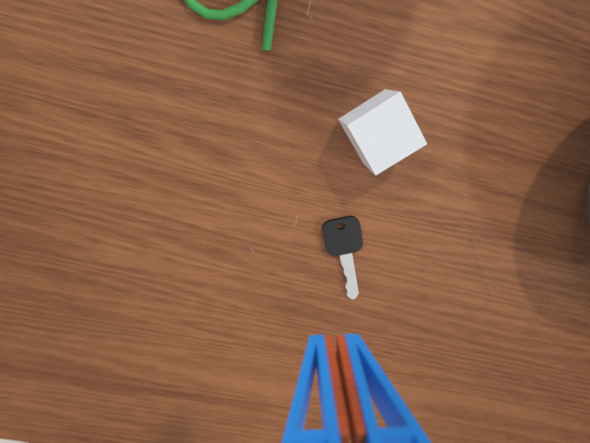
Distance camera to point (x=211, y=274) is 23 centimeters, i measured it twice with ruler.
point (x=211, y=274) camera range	23 centimeters
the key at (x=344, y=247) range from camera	23 centimeters
